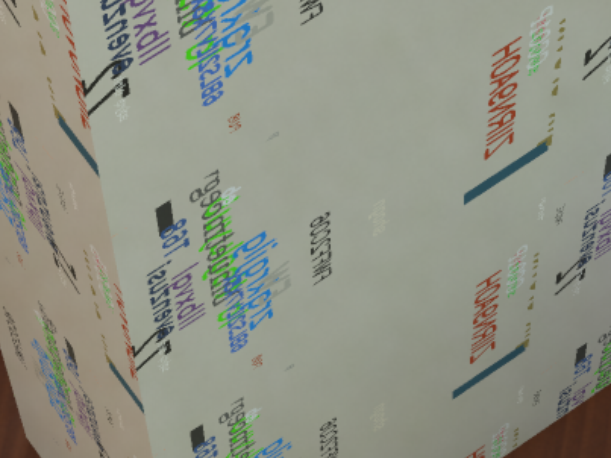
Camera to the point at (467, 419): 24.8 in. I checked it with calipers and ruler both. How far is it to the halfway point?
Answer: 12.4 in.
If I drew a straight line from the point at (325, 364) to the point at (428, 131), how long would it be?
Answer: 2.8 in.
